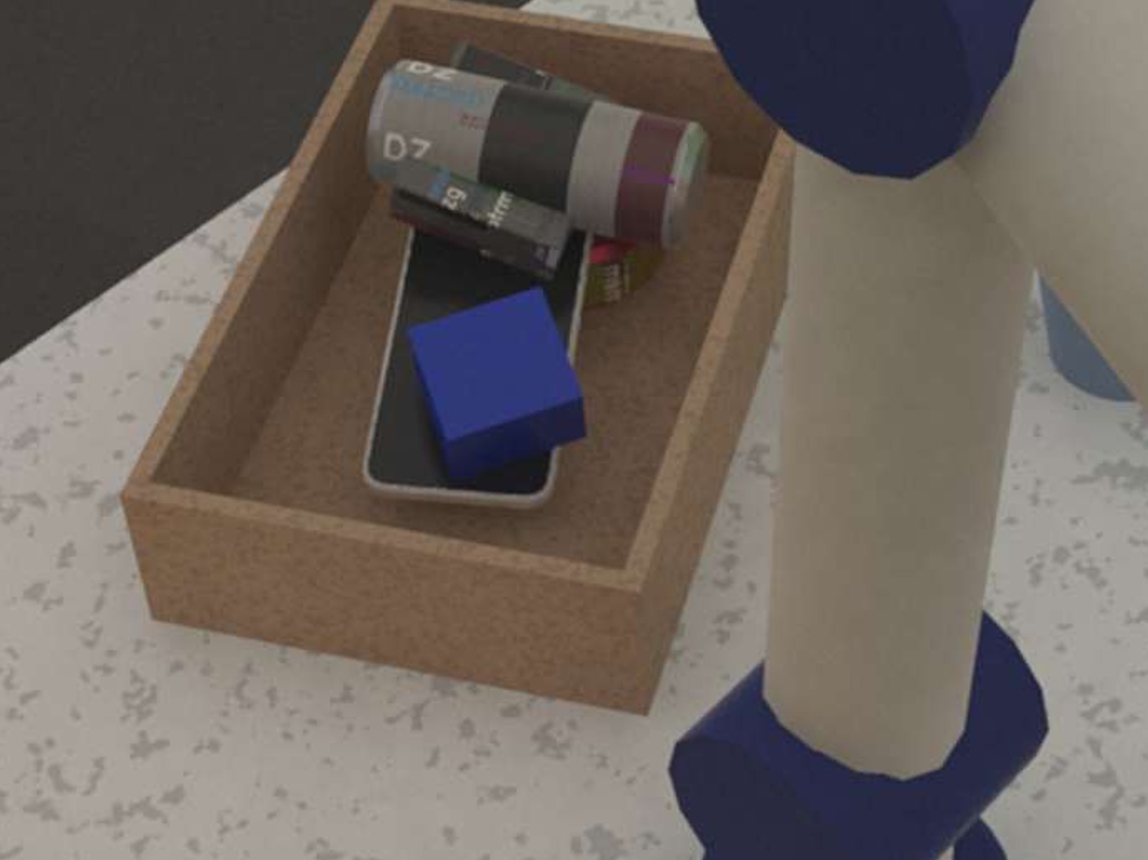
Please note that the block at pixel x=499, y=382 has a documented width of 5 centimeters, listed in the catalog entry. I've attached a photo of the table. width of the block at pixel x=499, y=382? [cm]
According to the information above, 5 centimeters.
